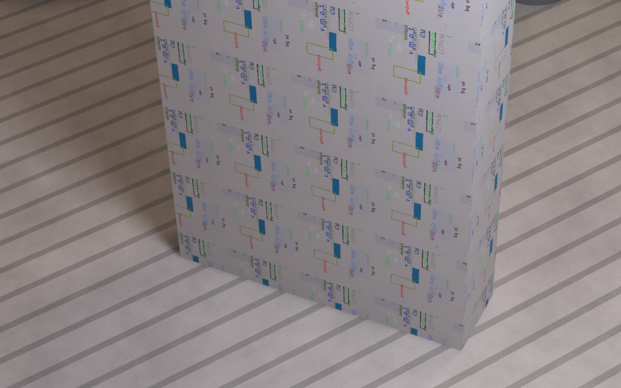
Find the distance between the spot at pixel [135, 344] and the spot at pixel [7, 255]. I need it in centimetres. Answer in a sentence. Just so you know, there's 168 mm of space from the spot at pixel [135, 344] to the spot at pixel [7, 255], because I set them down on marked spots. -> The direct distance between the spot at pixel [135, 344] and the spot at pixel [7, 255] works out to 16.8 cm.
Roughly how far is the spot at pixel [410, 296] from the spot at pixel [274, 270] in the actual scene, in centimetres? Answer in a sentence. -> As the crow flies, the spot at pixel [410, 296] to the spot at pixel [274, 270] is 12.8 cm.
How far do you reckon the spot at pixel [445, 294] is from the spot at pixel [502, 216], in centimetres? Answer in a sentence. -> The Euclidean distance from the spot at pixel [445, 294] to the spot at pixel [502, 216] measures 18.1 cm.
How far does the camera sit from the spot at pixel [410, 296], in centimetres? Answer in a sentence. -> The spot at pixel [410, 296] is at a depth of 120.3 cm.
